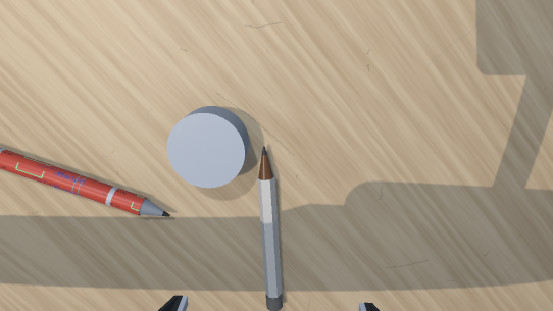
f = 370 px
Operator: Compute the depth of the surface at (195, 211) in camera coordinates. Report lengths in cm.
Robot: 22.6
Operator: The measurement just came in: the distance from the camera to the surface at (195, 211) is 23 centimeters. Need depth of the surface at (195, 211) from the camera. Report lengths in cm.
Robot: 23
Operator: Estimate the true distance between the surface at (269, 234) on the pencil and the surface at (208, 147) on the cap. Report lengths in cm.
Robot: 6.5
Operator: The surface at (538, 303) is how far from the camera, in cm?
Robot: 23.7
